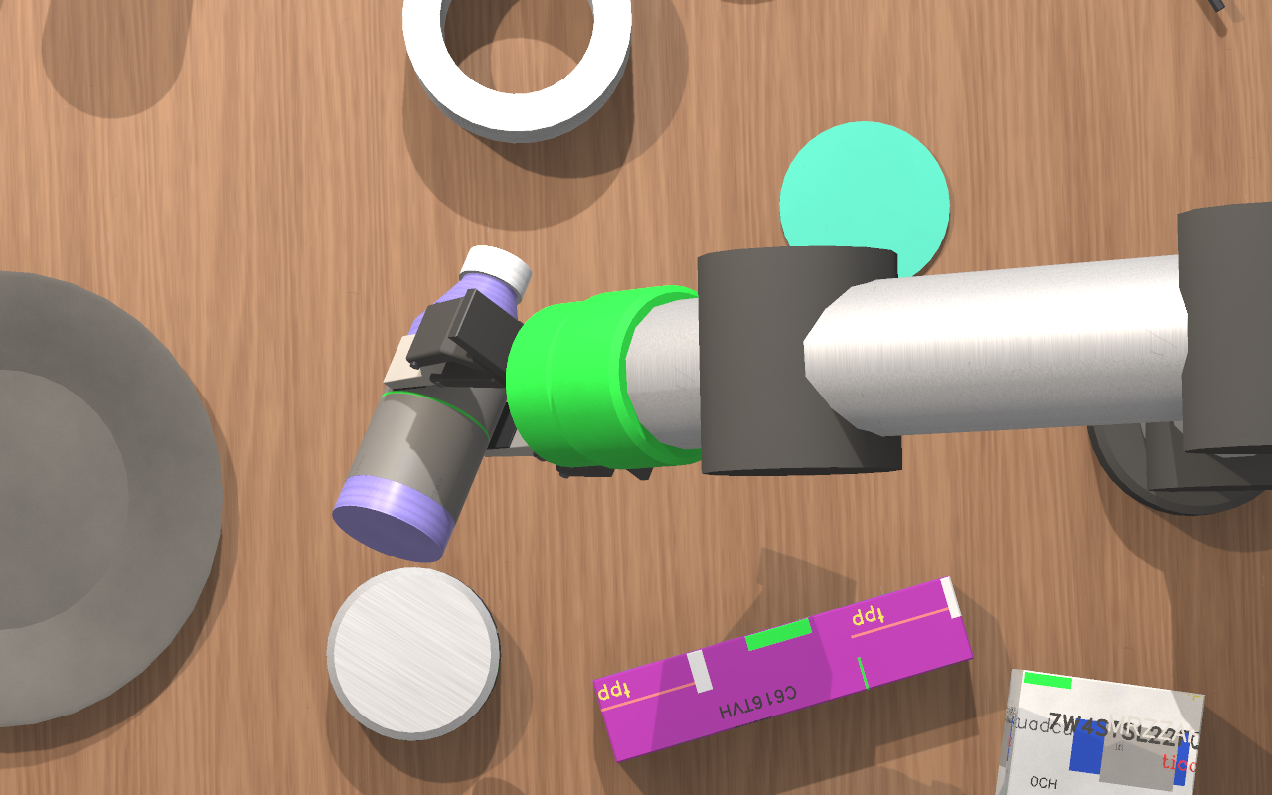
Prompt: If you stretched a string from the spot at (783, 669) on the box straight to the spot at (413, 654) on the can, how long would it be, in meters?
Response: 0.18 metres

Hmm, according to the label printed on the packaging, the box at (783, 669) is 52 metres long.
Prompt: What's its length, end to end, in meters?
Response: 52 metres can't be right. It looks like about 0.18 metres.

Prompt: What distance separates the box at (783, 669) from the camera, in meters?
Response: 1.94 metres

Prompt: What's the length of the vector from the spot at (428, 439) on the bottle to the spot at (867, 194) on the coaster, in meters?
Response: 0.37 metres

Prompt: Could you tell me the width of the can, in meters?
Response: 0.08 metres

